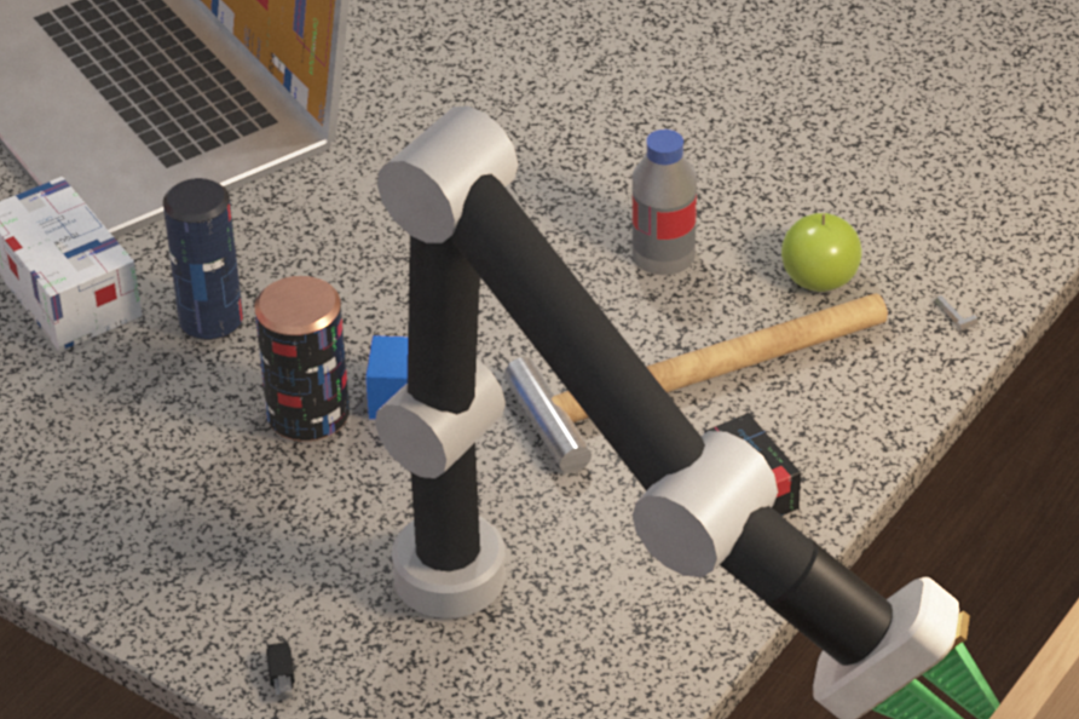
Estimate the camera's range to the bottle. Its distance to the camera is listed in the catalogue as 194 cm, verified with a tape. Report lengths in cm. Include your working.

Depth ≈ 194.0 cm, as given
Answer: 194.0 cm
